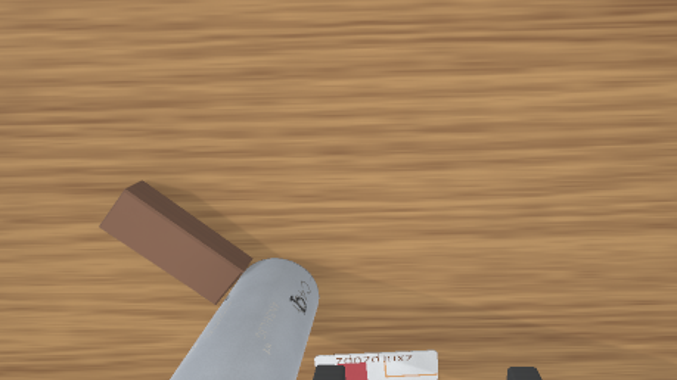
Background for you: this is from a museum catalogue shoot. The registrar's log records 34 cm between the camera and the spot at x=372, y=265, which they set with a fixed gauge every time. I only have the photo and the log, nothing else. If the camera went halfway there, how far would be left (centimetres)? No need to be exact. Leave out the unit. 17
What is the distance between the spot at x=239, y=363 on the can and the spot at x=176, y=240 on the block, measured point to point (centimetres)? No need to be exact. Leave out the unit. 13
